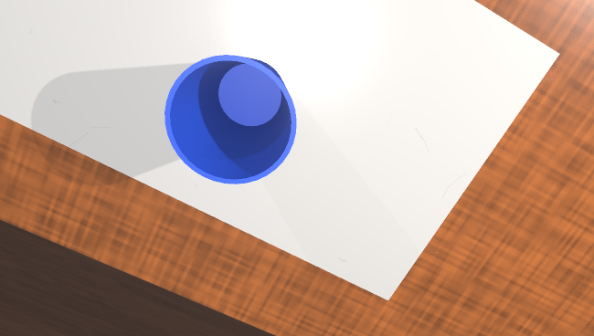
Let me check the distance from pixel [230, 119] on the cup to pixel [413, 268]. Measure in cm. ~19.5 cm
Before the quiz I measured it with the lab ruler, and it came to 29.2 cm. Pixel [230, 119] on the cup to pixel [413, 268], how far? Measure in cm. 29.2 cm
